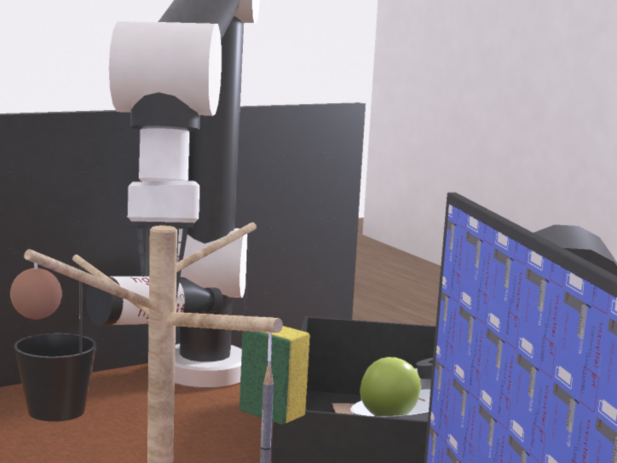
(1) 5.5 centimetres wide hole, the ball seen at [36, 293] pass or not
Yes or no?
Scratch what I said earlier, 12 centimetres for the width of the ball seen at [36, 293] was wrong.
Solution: Yes.
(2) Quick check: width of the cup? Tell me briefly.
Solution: In reality, the cup is 7.3 centimetres wide.
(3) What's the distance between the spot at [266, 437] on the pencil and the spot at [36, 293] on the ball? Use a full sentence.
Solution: Going straight from the spot at [266, 437] on the pencil to the spot at [36, 293] on the ball covers 24.5 centimetres.
